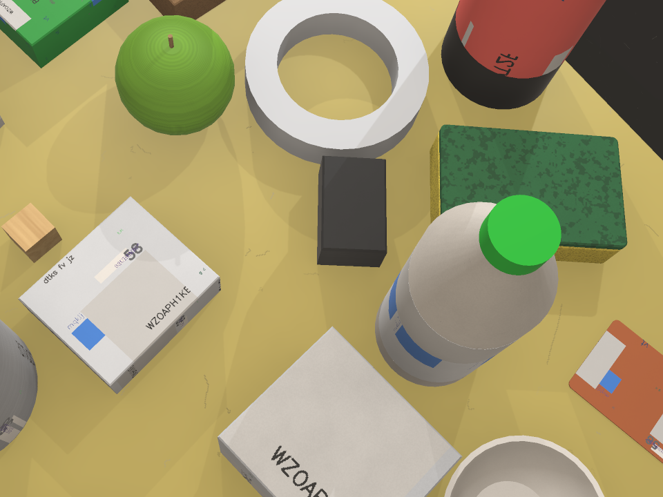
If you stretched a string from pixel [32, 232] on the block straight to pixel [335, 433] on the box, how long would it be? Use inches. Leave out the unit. 8.2
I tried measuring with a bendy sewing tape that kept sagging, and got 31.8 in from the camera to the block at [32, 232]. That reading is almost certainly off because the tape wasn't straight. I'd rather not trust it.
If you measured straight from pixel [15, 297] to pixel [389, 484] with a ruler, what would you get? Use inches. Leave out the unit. 9.4
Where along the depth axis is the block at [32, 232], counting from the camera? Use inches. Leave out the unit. 18.4
